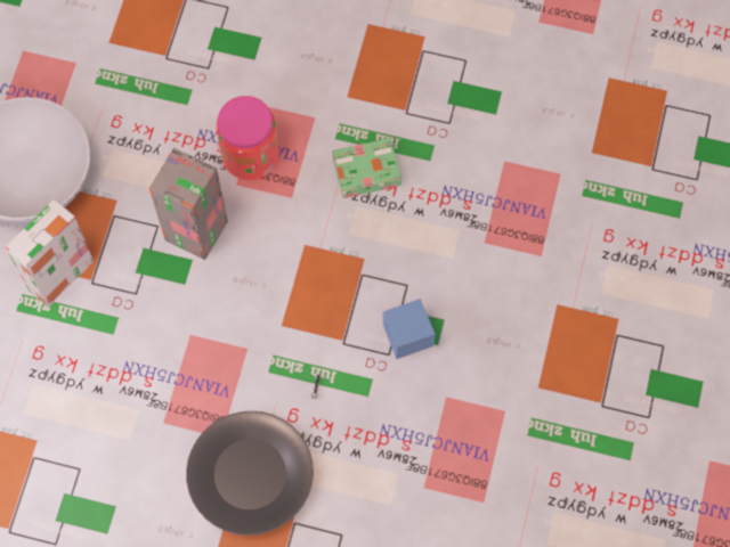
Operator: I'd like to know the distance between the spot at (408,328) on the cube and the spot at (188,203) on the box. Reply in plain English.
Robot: Just about 0.36 m.
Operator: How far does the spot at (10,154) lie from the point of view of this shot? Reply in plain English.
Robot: The depth is 2.53 m.
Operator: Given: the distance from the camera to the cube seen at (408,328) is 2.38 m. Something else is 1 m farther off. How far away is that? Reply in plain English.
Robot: Going by the figure you gave, it's 3.38 m.
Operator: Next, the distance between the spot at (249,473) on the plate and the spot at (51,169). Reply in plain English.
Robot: Straight line: 0.56 m.
